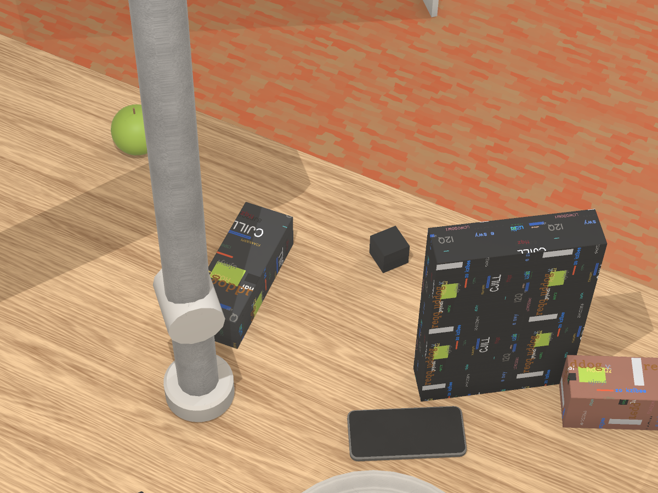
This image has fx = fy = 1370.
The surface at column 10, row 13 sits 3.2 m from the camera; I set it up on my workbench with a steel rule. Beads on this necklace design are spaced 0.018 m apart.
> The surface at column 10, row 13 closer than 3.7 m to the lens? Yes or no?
yes
